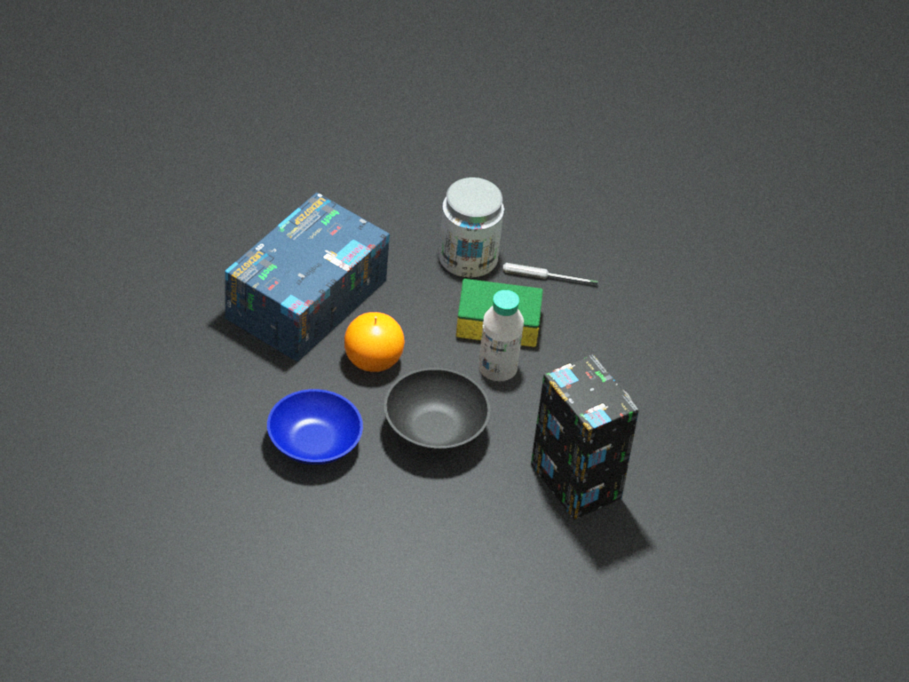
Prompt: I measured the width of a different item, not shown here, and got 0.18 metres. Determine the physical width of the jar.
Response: Approximately 0.07 metres.

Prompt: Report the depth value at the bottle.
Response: It's about 2.81 metres away.

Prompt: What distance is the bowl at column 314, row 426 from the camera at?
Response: Its depth is about 2.79 metres.

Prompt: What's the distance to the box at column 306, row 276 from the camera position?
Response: The camera is 2.84 metres from the box at column 306, row 276.

